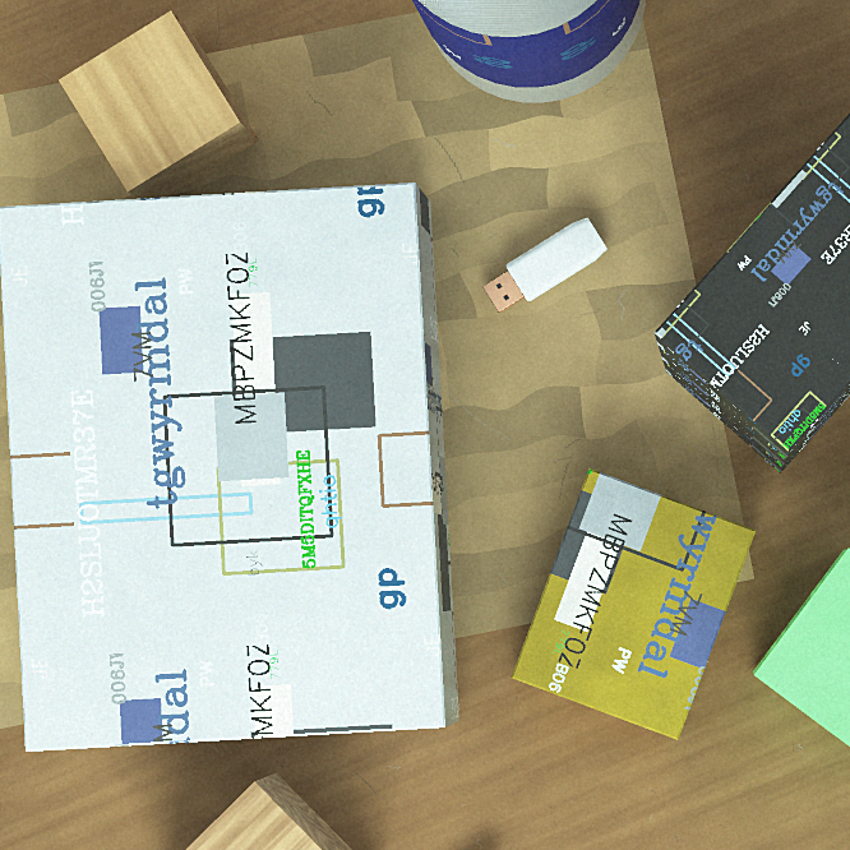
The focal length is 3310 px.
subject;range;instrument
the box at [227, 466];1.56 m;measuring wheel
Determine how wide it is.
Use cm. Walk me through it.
Depth = 156.0 cm, as given
Opposite edges: (11, 478), (443, 454)
Size in pixels = √((443 − 11)² + (478 − 454)²) = 433 px
Physical size = depth × size in pixels ÷ focal length = 156.0 × 433 ÷ 3310 = 20.4 cm
